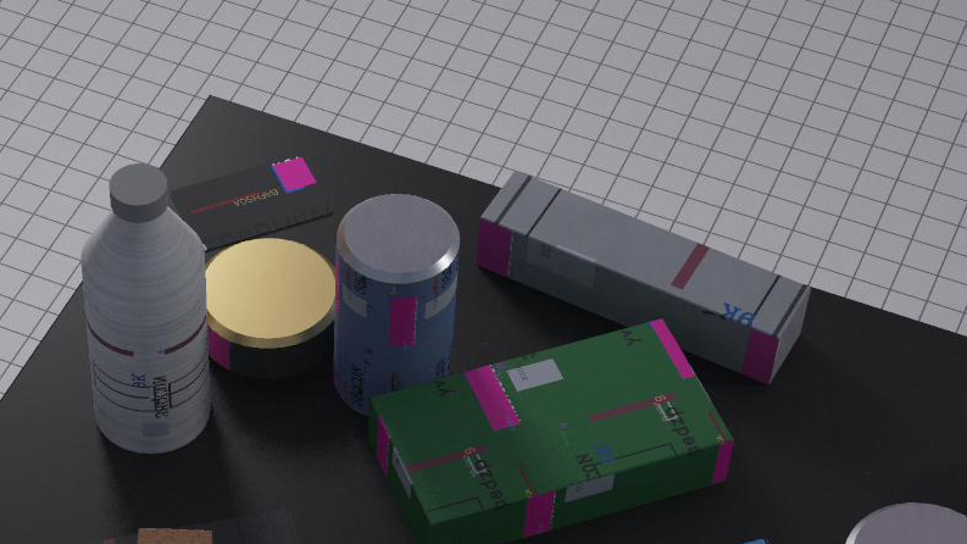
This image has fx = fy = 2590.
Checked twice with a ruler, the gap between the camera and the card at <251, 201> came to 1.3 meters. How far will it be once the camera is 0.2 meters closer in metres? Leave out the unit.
1.1

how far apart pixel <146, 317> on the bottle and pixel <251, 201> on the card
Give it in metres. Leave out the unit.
0.19

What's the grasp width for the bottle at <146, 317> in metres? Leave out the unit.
0.05

